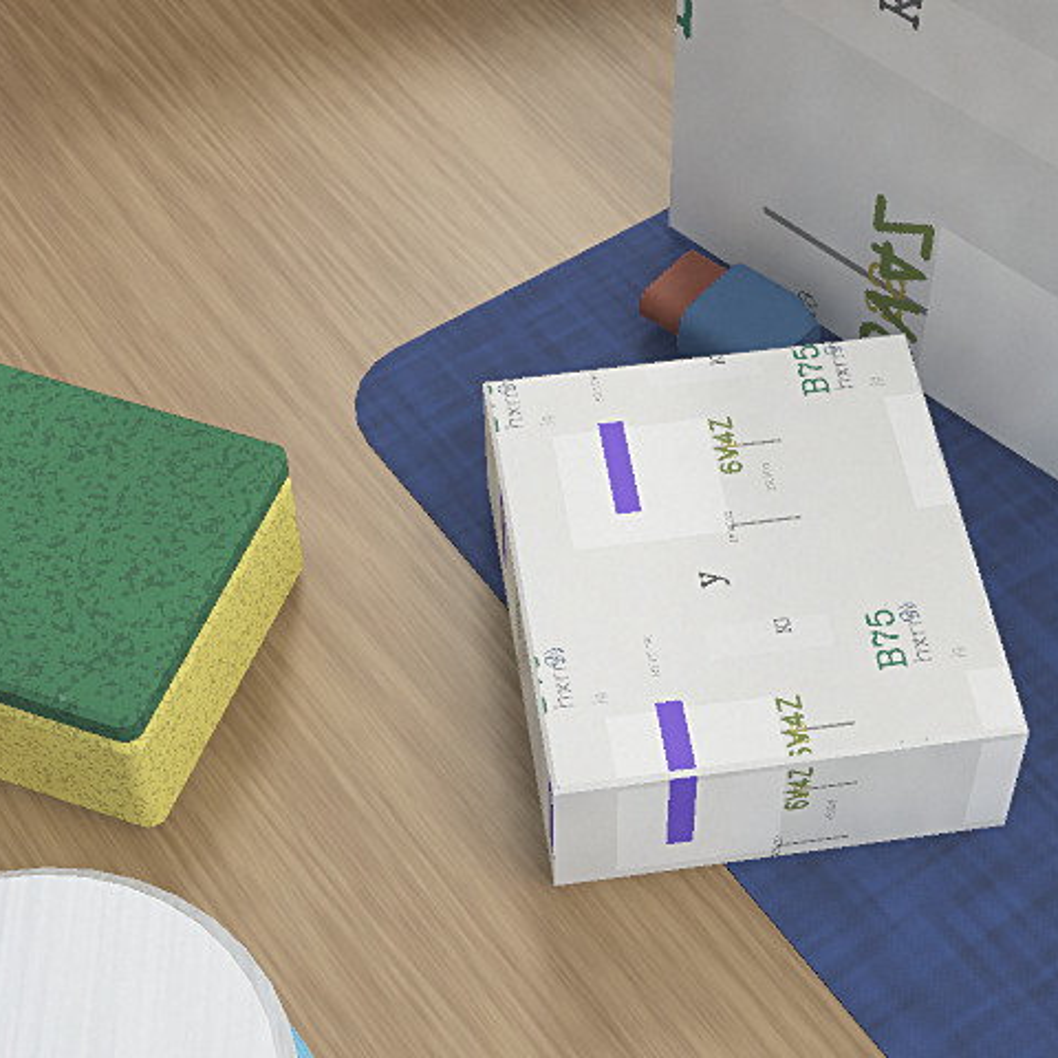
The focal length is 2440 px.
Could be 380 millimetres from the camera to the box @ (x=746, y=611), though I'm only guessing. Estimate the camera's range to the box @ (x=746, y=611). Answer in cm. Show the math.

Real size: about 7.0 cm
Opposite edges: (515, 635), (978, 572)
Apparent size = sqrt((978 - 515)^2 + (635 - 572)^2) = 467 px
Depth = focal length * real size / apparent size = 2440 * 7.0 / 467 = 36.6 cm
